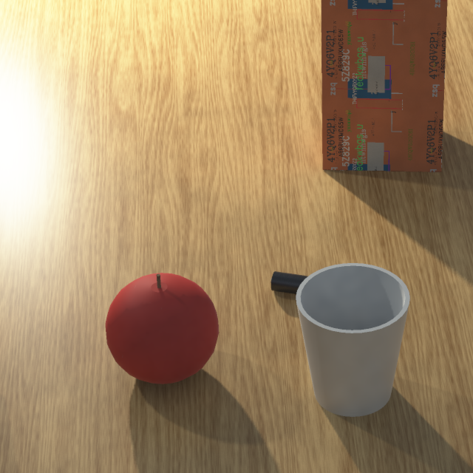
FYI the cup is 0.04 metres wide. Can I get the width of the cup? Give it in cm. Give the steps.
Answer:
Real span: about 4.0 cm (given)
So the width is 4.0 cm.
